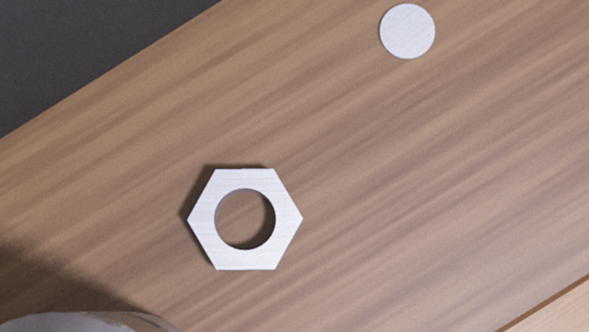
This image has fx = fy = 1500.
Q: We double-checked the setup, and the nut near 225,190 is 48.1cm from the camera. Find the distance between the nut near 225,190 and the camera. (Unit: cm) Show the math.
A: Depth ≈ 48.1 cm (given)
Answer: 48.1 cm
